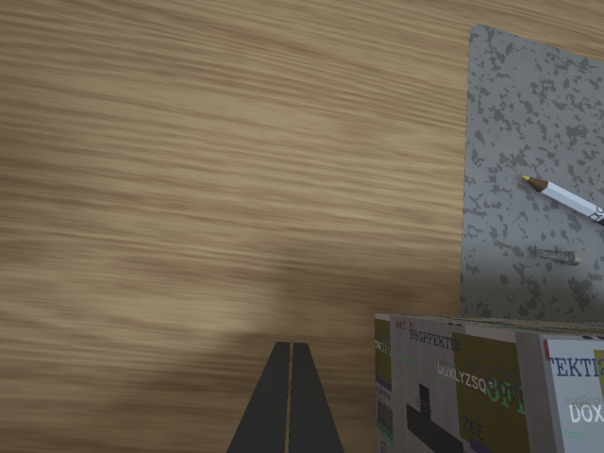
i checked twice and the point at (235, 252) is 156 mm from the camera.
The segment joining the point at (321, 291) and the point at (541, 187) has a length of 165 mm.
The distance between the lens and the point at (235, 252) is 156 mm.
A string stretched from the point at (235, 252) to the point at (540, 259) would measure 193 mm.
